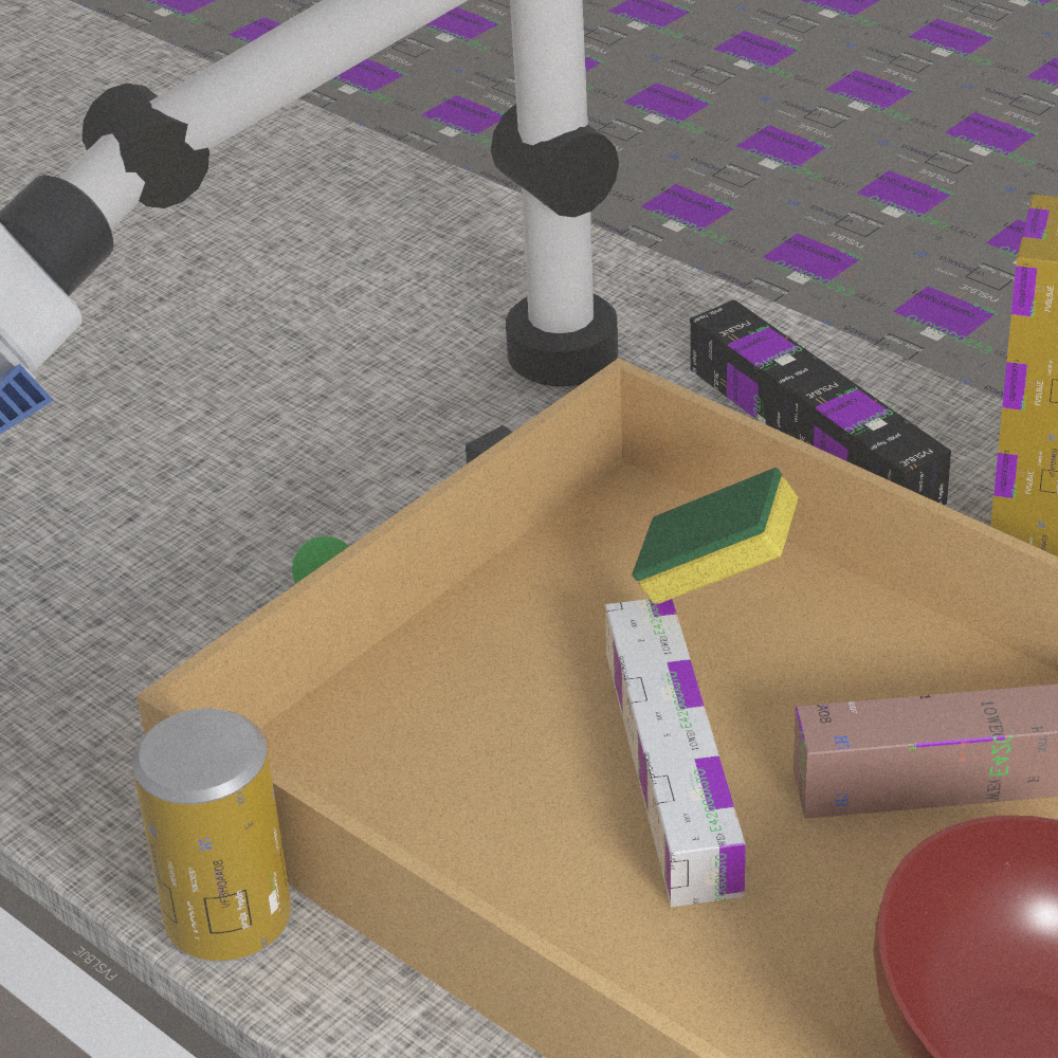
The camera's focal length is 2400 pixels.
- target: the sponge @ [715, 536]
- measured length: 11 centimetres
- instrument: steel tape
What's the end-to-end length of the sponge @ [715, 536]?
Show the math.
Physical size = 11.0 cm (given)
Answer: 11.0 cm
